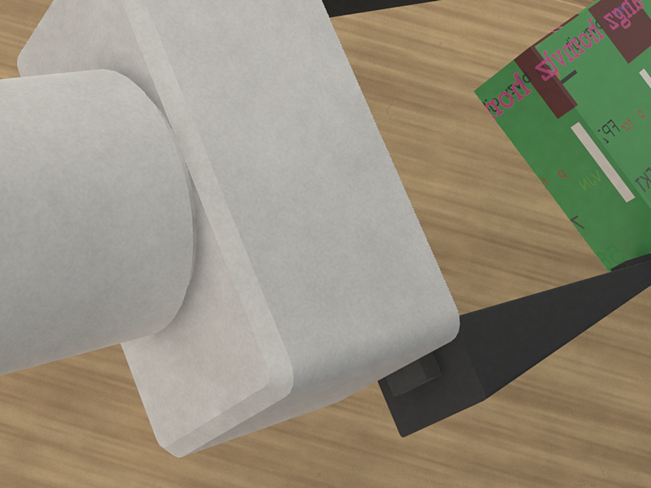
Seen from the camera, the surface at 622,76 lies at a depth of 353 mm.
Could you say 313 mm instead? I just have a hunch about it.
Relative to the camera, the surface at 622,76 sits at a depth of 353 mm.
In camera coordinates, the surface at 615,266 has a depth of 340 mm.
